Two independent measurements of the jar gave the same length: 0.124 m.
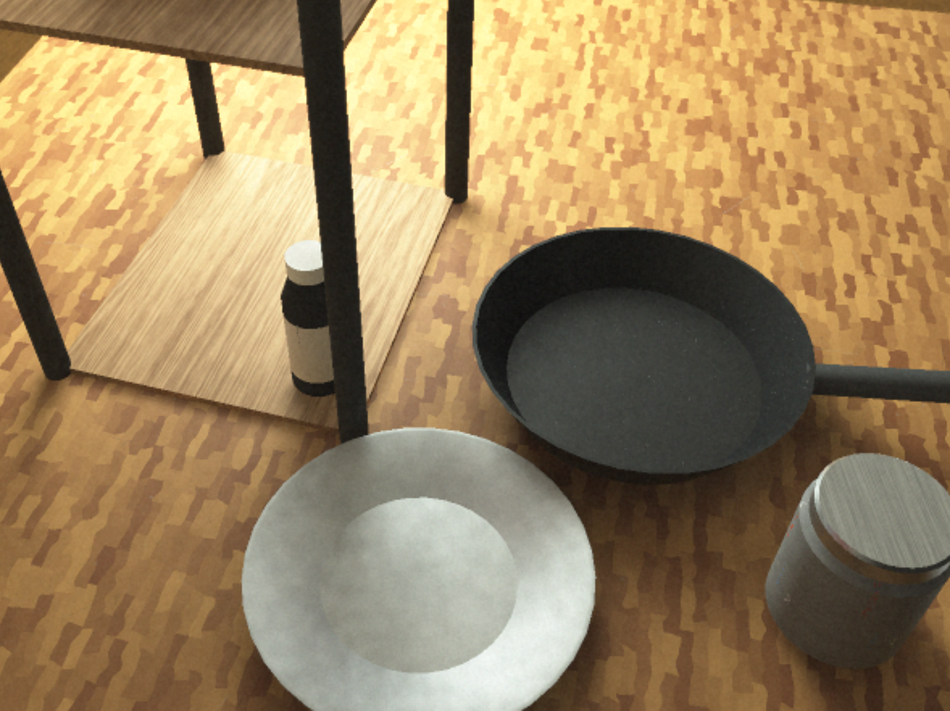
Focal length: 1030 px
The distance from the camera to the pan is 0.769 m.
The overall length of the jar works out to 0.124 m.
